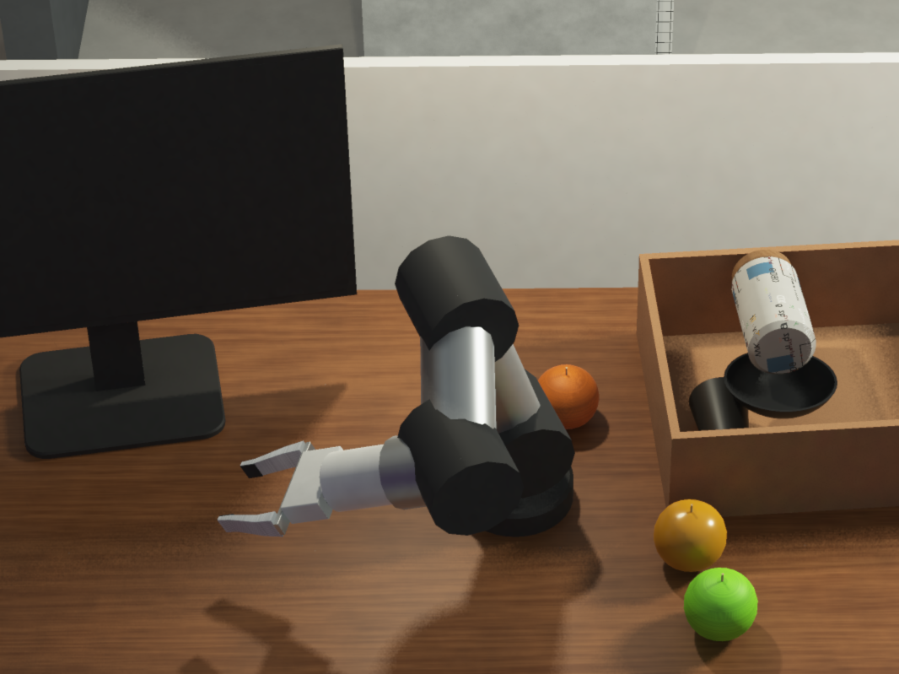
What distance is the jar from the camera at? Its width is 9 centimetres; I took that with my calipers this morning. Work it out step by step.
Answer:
True size = 9.0 cm, as given
Edges: (740, 320), (804, 303)
Size in the image = √((804 − 740)² + (320 − 303)²) = 66 px
Focal length ≈ 2730 px
Distance = focal length × true size ÷ size in the image = 2730 × 9.0 ÷ 66 = 372.3 cm
